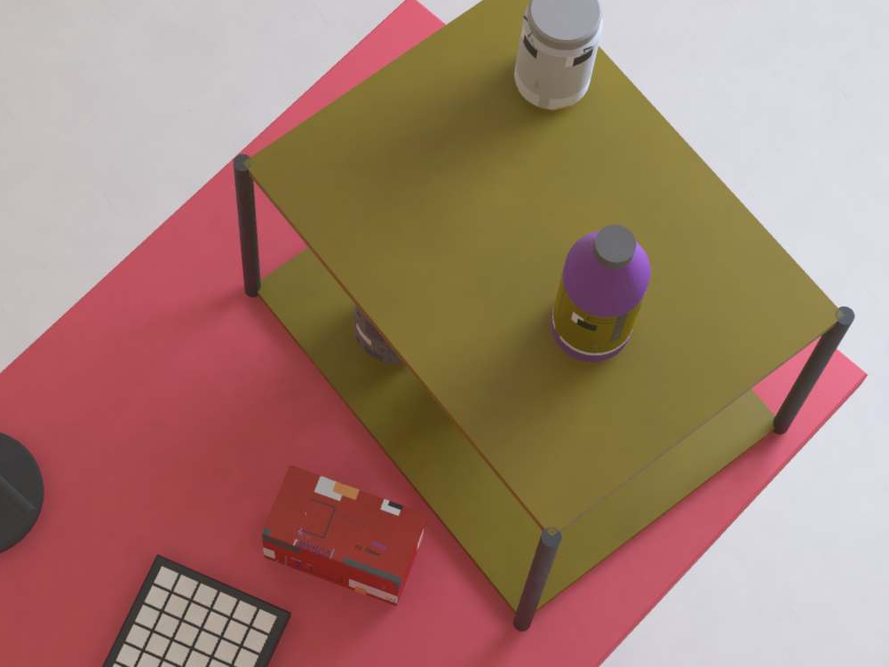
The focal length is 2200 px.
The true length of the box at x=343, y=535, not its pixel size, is 0.4 ft.
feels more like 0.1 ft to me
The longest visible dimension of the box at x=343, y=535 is 0.4 ft.
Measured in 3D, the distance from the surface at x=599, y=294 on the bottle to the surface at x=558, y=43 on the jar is 0.7 ft.
